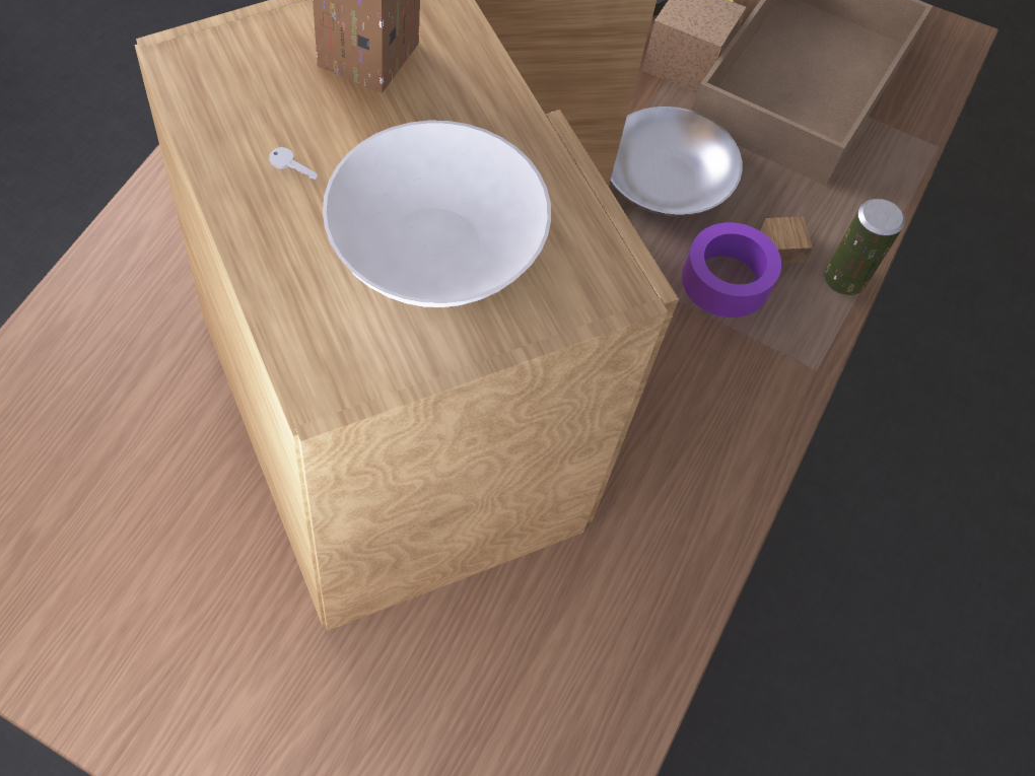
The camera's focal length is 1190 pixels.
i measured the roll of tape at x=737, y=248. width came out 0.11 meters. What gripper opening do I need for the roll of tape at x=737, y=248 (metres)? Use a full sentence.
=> The roll of tape at x=737, y=248 measures 0.11 meters across.
